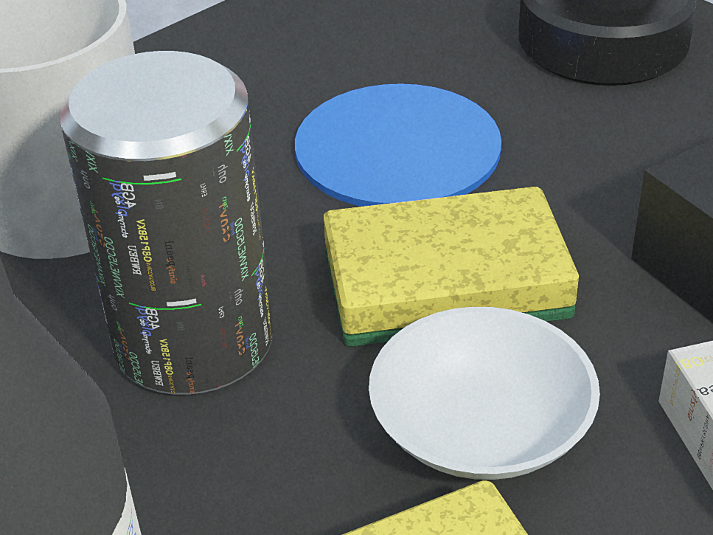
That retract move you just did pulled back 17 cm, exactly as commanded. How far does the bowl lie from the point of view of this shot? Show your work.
Actual span ≈ 8.5 cm
Edges: (369, 393), (599, 393)
Span in the image = 599 − 369 = 230 px
Focal length ≈ 1240 px
Depth = focal length × actual span ÷ span in the image = 1240 × 8.5 ÷ 230 = 45.8 cm
